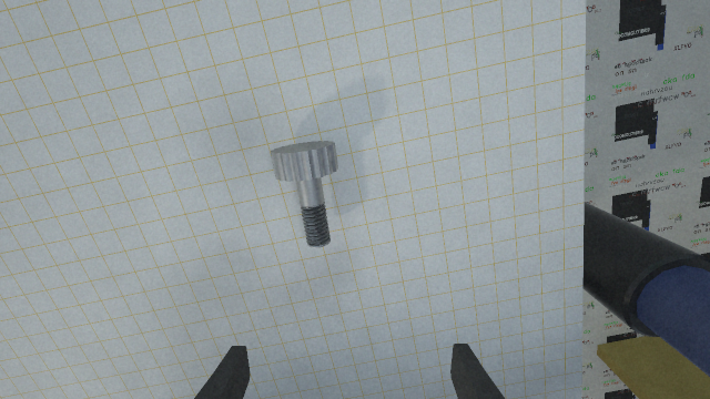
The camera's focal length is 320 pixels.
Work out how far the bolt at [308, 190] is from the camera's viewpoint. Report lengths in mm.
Around 242 mm
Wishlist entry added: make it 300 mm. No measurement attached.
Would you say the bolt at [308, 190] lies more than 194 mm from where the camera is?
Yes
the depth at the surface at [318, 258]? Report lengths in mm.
Around 297 mm
